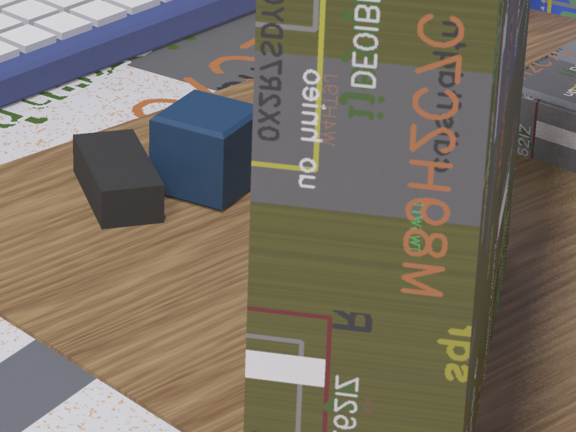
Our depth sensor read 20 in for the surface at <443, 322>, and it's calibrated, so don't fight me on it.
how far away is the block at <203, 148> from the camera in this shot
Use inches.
27 in
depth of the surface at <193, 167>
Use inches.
27.2 in
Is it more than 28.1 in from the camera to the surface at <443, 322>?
no
